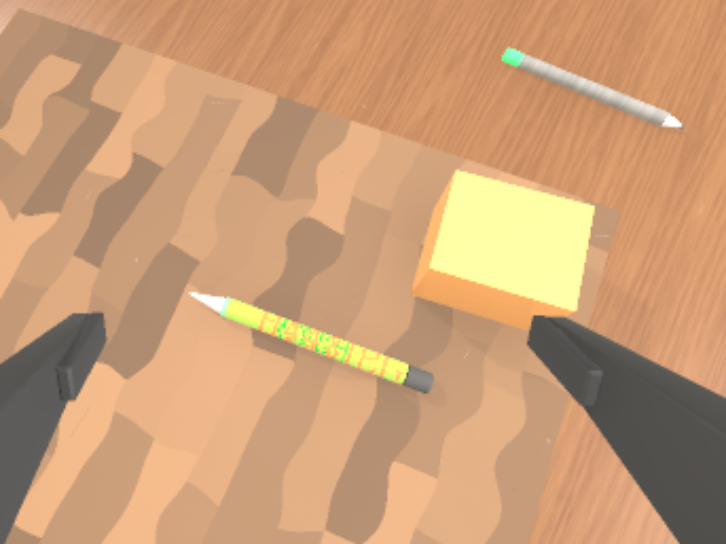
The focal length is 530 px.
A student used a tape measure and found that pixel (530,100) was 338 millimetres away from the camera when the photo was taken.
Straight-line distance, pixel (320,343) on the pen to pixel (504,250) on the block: 96 millimetres.
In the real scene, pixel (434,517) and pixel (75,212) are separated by 250 millimetres, point to point.
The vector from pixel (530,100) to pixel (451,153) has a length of 59 millimetres.
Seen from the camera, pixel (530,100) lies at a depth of 338 millimetres.
